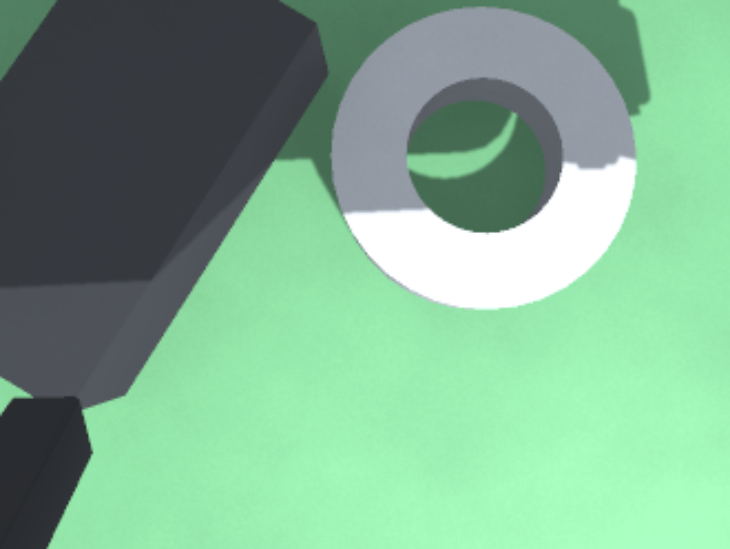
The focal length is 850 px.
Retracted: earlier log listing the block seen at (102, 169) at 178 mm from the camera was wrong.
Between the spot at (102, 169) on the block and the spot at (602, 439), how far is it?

117 mm.

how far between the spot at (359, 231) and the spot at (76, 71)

60 mm.

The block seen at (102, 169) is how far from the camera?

156 mm.

